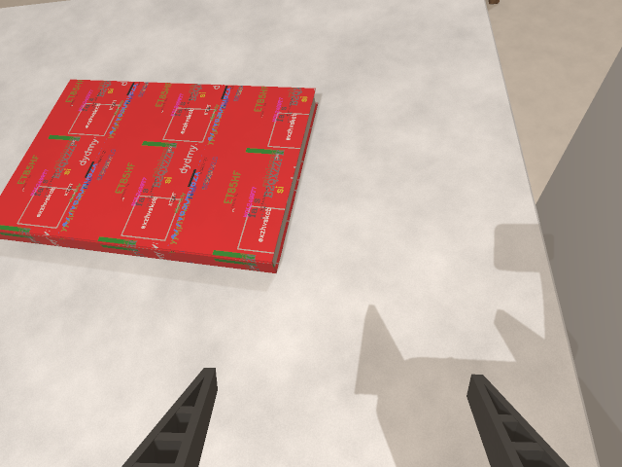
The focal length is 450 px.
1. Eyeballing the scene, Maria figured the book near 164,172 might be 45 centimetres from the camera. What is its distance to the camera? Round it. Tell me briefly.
I'd estimate 37 centimetres.
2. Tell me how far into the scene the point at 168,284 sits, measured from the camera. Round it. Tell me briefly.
34 centimetres, roughly.
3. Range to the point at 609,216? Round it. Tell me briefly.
About 64 centimetres from the camera.
